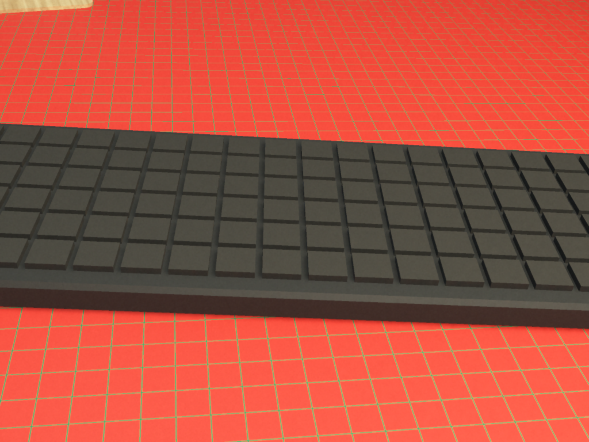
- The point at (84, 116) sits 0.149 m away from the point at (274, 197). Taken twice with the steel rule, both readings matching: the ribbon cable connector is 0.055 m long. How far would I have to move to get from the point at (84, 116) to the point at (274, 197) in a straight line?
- 0.149 m
